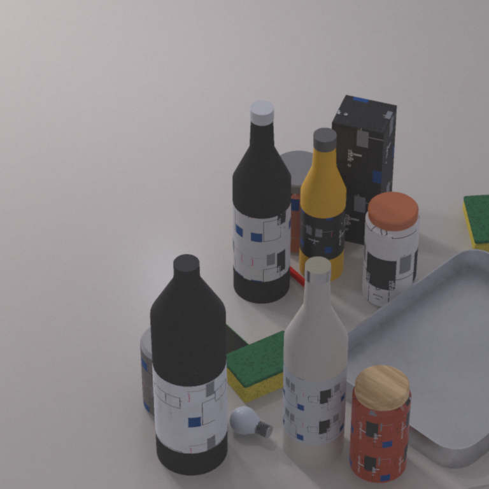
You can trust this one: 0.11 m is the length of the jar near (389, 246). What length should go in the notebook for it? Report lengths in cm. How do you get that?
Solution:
Real span ≈ 11.0 cm (as stated)
Answer: 11.0 cm
